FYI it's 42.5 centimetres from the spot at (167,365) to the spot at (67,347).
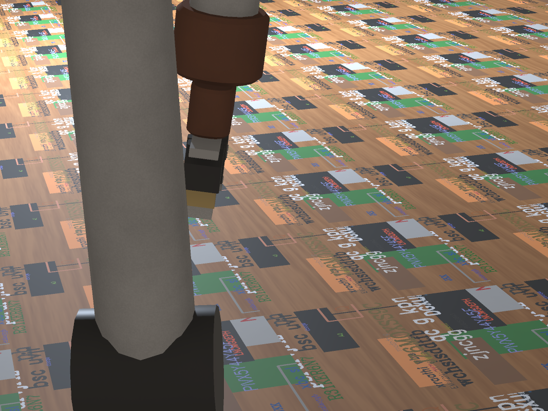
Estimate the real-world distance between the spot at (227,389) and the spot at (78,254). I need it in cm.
I get 33.3 cm.
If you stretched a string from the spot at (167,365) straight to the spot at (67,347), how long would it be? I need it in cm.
Straight line: 42.5 cm.
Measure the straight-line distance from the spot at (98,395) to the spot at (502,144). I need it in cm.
I get 99.5 cm.
